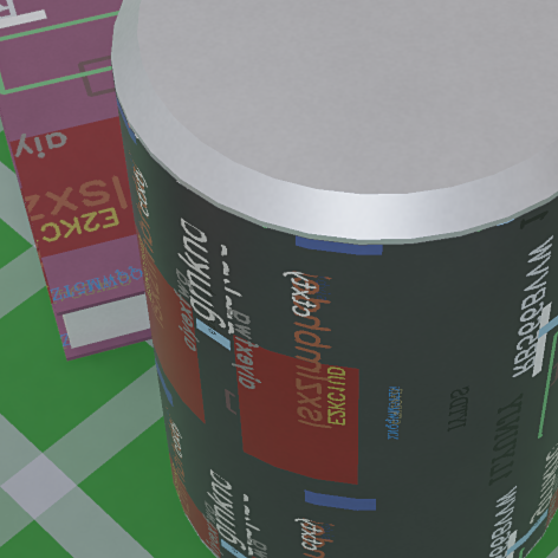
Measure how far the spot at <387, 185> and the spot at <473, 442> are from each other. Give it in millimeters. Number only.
57

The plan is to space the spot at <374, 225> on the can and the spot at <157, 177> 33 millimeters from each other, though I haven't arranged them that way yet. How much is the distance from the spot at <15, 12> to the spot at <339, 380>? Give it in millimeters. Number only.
169

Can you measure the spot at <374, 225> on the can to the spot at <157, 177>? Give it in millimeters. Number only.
32

